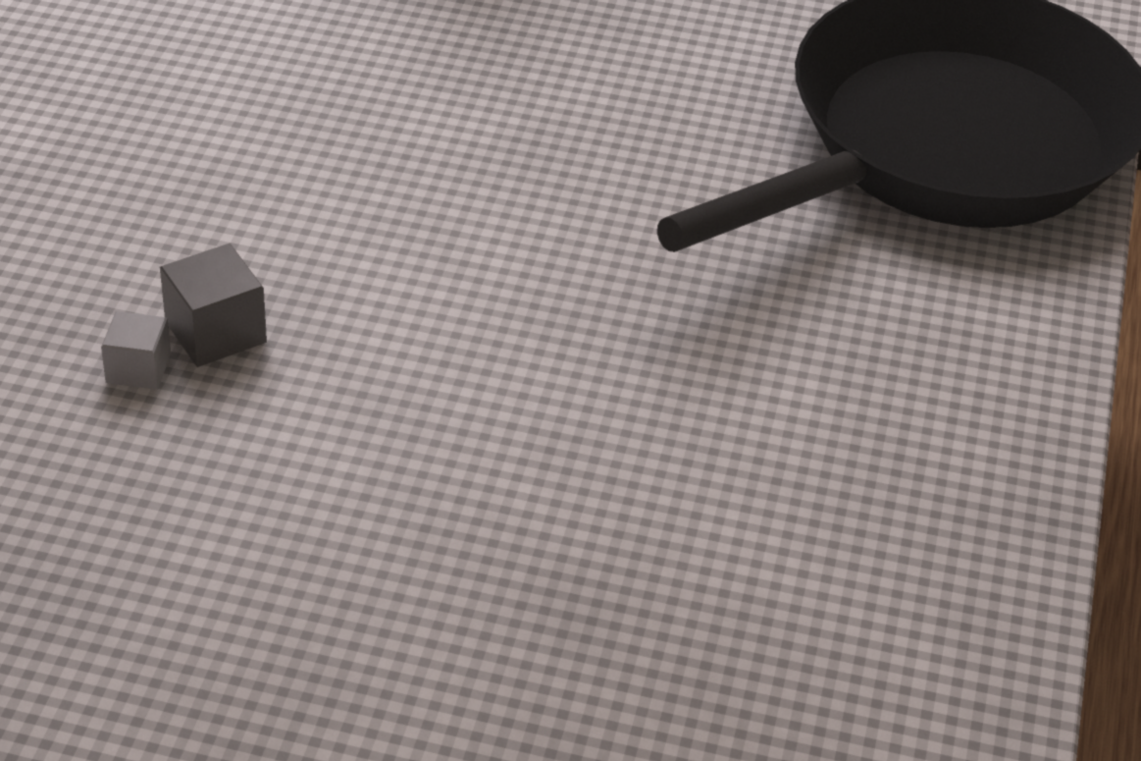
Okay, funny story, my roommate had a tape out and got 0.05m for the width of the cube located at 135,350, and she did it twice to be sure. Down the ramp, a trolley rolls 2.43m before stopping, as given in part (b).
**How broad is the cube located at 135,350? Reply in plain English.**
Edge to edge, the cube located at 135,350 spans 0.05m.

